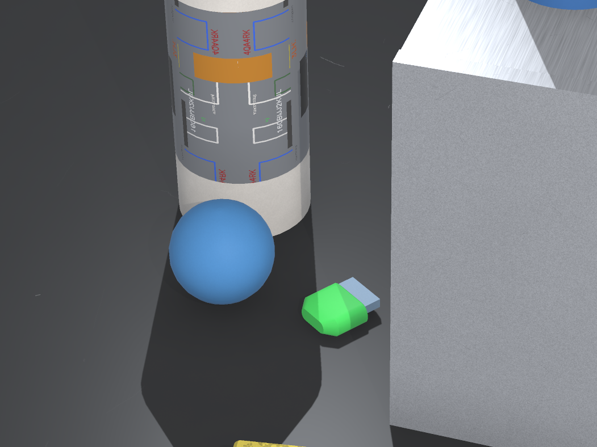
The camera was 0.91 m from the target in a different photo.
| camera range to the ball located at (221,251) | 1.05 m |
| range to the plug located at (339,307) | 1.07 m |
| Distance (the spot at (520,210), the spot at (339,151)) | 0.31 m |
